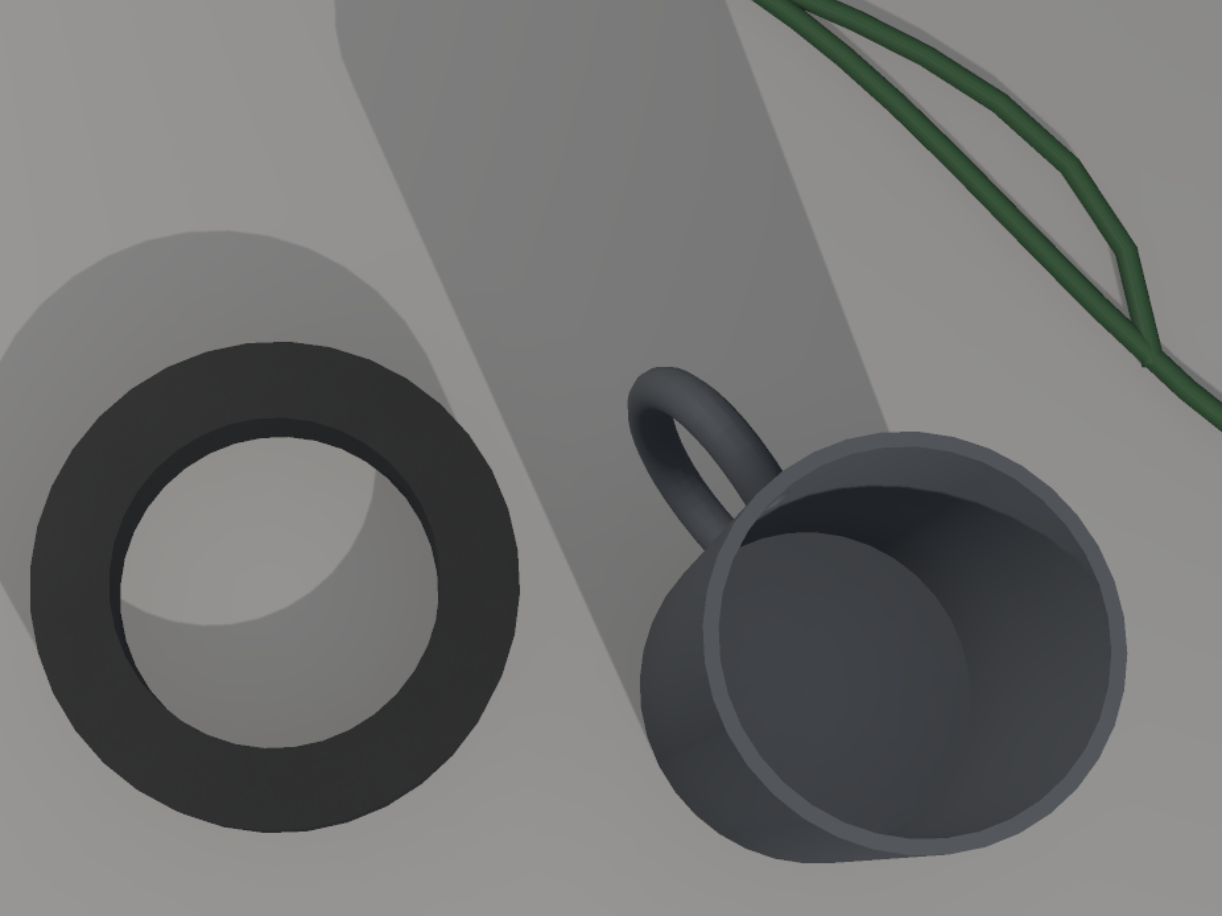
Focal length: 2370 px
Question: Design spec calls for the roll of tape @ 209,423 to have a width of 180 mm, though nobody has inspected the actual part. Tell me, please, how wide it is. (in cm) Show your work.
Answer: Distance from the camera: about 54.3 cm
Opposite edges: (59, 474), (490, 698)
Size in pixels = sqrt((490 - 59)^2 + (698 - 474)^2) = 486 px
Actual size = distance from the camera * size in pixels / focal length = 54.3 * 486 / 2370 = 11.1 cm
